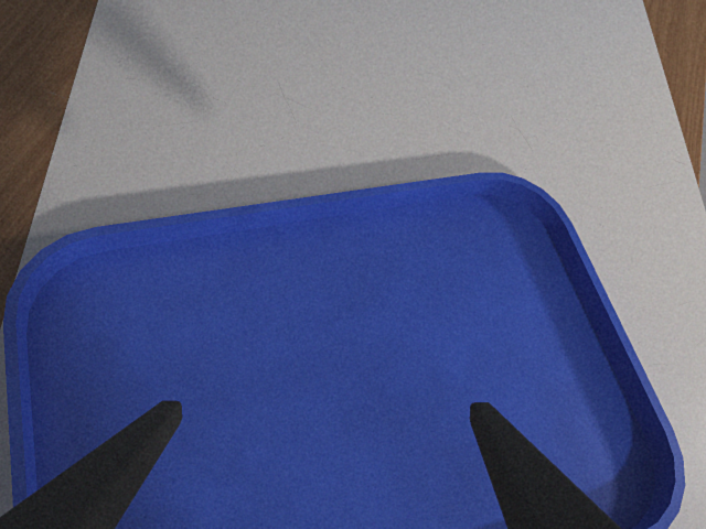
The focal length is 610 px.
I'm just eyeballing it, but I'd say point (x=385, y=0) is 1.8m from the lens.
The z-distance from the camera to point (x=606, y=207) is 0.38m.
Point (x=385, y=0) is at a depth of 0.43m.
